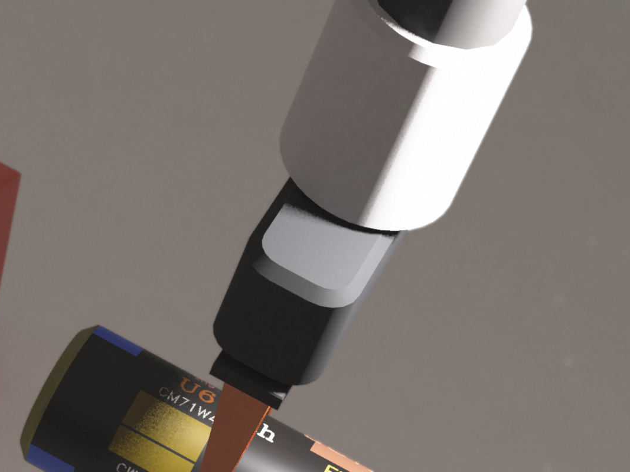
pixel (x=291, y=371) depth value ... 780 mm
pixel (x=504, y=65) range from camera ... 742 mm
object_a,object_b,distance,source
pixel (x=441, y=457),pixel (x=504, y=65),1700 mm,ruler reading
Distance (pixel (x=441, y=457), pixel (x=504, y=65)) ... 1700 mm
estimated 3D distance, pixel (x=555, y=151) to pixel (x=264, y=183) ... 363 mm
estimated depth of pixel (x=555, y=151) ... 2895 mm
